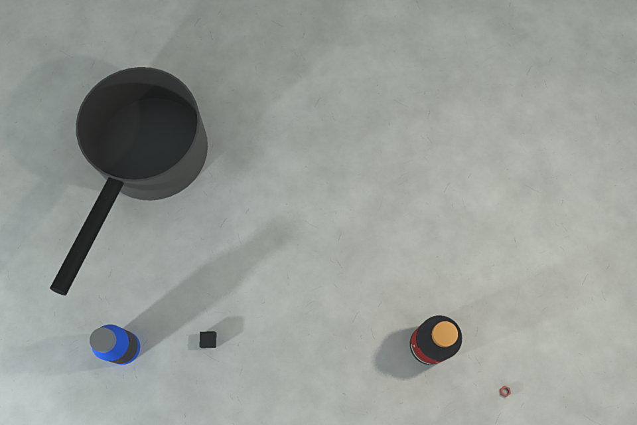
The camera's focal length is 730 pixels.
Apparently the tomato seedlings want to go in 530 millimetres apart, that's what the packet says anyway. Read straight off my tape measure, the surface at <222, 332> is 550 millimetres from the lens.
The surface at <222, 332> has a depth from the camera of 550 millimetres.
